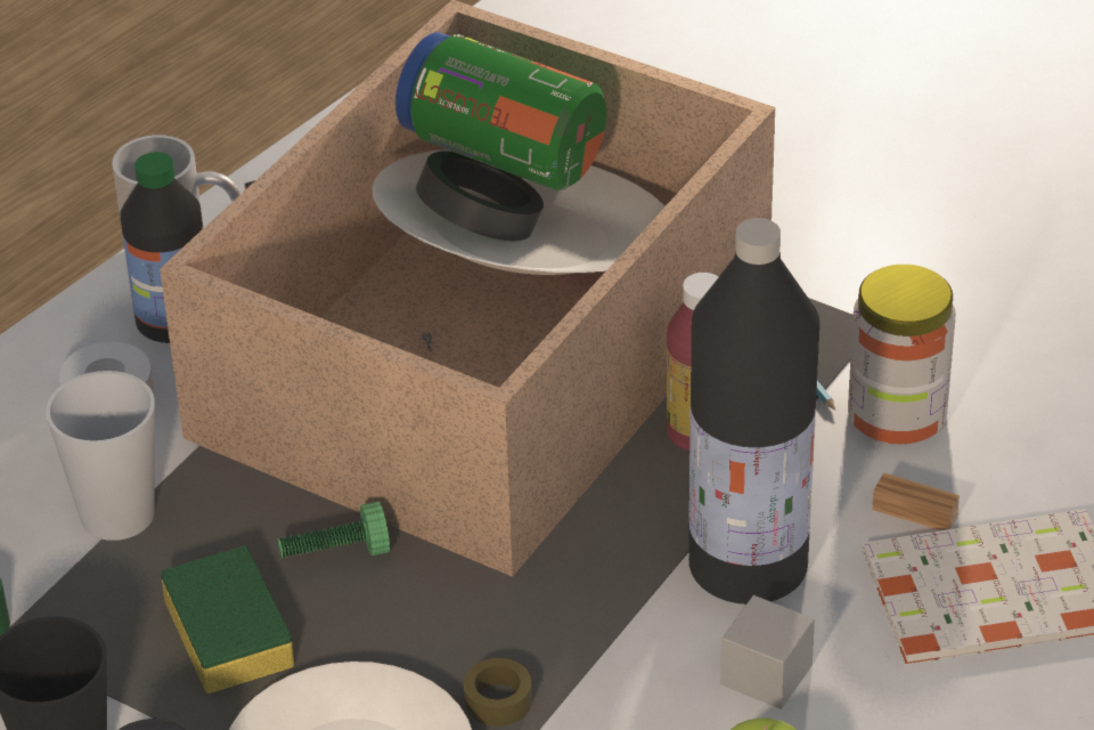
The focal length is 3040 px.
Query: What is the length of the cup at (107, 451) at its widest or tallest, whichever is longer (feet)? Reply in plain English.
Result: The longest visible dimension of the cup at (107, 451) is 0.4 feet.
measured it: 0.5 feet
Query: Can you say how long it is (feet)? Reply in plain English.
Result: The longest visible dimension of the cup at (107, 451) is 0.5 feet.
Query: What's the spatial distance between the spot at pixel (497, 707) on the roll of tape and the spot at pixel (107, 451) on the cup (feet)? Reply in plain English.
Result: The distance from the spot at pixel (497, 707) on the roll of tape to the spot at pixel (107, 451) on the cup is 1.4 feet.
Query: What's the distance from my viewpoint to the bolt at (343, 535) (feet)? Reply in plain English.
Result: The distance between the lens and the bolt at (343, 535) is 9 feet.
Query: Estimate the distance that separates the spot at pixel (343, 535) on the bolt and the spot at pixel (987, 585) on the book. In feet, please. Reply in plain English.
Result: The direct distance between the spot at pixel (343, 535) on the bolt and the spot at pixel (987, 585) on the book works out to 1.9 feet.
